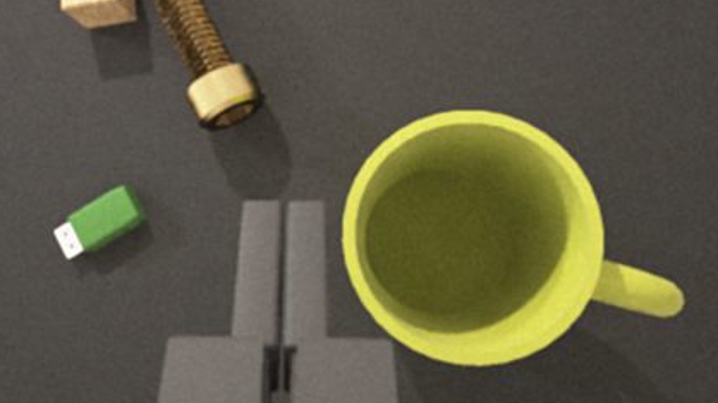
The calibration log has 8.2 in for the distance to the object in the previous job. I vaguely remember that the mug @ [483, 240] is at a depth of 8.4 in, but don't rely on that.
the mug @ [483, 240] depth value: 9.9 in
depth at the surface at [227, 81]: 9.2 in
